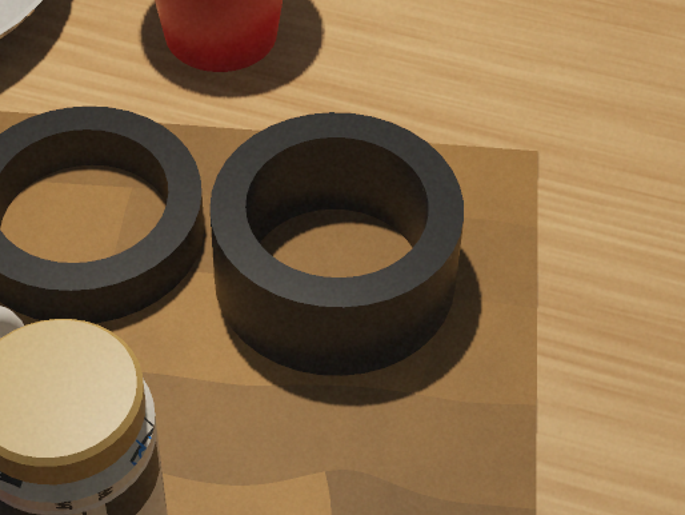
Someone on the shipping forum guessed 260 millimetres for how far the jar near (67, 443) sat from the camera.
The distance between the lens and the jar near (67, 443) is 508 millimetres.
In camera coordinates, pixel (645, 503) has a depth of 642 millimetres.
